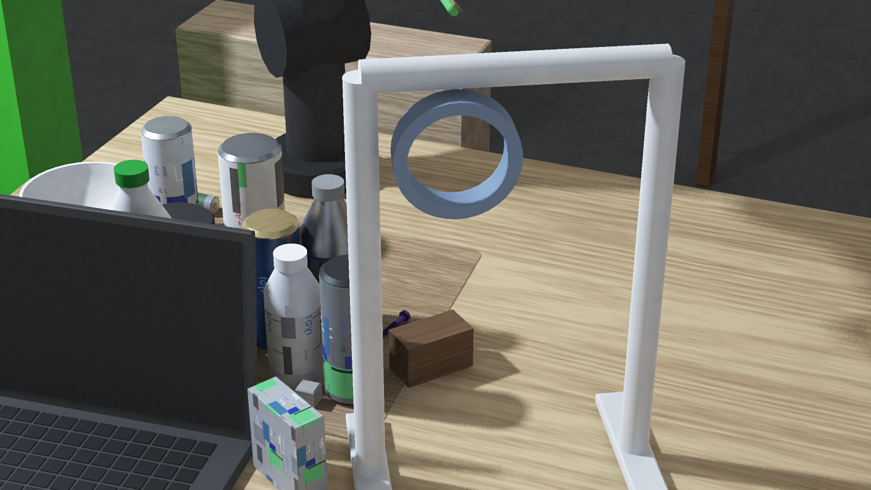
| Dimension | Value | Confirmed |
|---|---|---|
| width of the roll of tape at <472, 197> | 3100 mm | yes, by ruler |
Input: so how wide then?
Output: About 95 mm, going by the photo. Is 3100 mm a typo?
